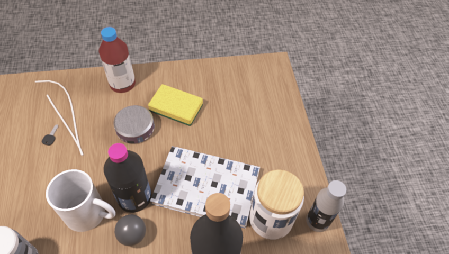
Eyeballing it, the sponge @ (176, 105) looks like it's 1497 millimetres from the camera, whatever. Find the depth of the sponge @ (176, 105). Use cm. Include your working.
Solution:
Real span ≈ 11.0 cm
Opposite edges: (154, 96), (198, 113)
Span in pixels = √((198 - 154)² + (113 - 96)²) = 47 px
Focal length ≈ 400 px
Distance from the camera = focal length × real span / span in pixels = 400 × 11.0 / 47 = 93.6 cm
